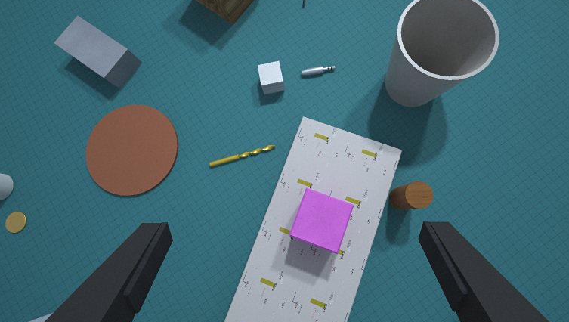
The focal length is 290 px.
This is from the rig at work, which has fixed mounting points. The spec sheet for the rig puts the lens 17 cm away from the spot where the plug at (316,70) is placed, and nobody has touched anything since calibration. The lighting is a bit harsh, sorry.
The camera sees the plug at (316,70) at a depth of 17 cm.
